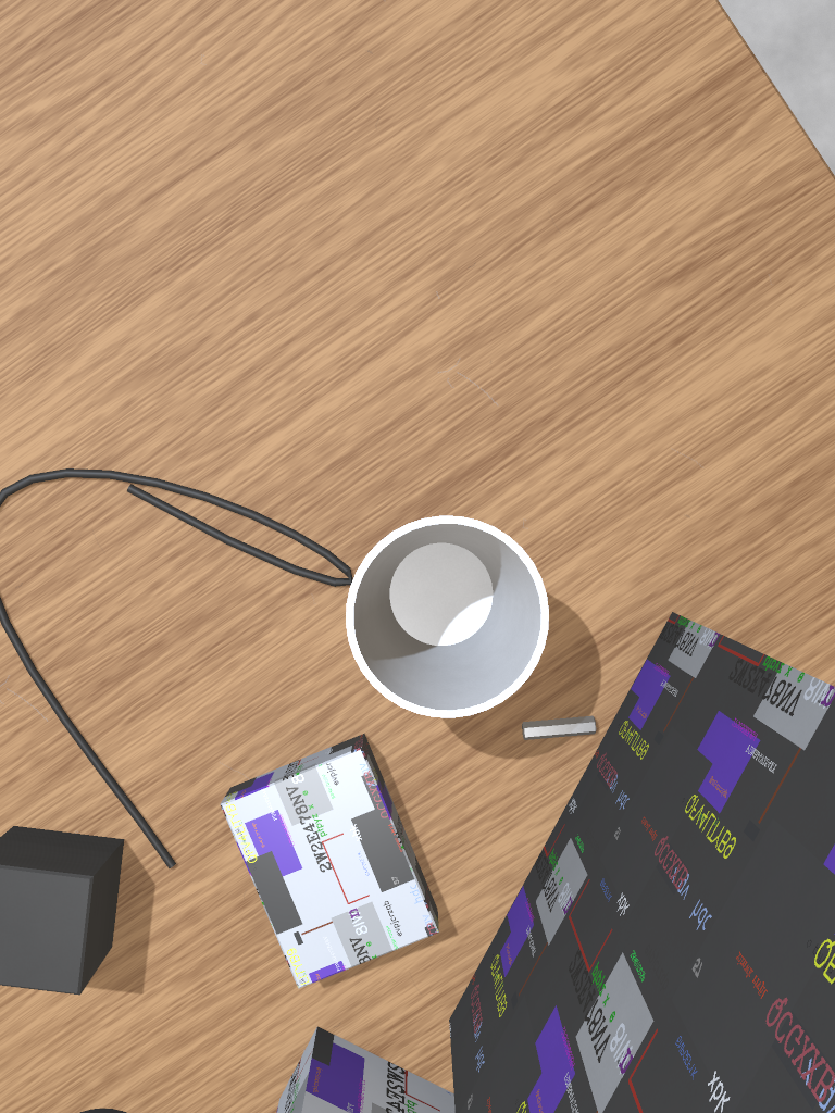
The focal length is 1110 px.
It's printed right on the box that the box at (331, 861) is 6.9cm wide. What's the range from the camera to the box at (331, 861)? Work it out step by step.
Real span = 6.9 cm (given)
Edges: (257, 892), (405, 830)
Span in pixels = √((405 − 257)² + (892 − 830)²) = 160 px
Distance from the camera = focal length × real span / span in pixels = 1110 × 6.9 / 160 = 47.9 cm
